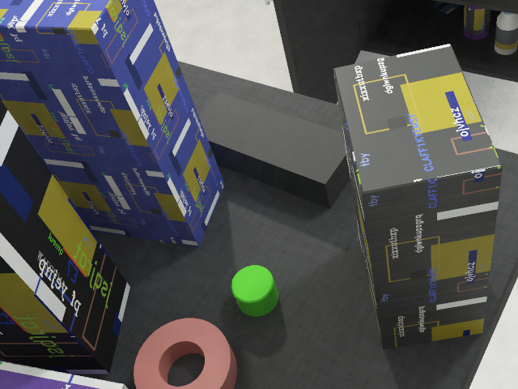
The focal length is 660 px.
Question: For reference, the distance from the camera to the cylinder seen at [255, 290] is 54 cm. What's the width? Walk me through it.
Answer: Depth = 54.0 cm (given)
Endpoints: (236, 299), (274, 282)
Size in pixels = √((274 − 236)² + (299 − 282)²) = 42 px
Physical size = depth × size in pixels / focal length = 54.0 × 42 / 660 = 3.4 cm
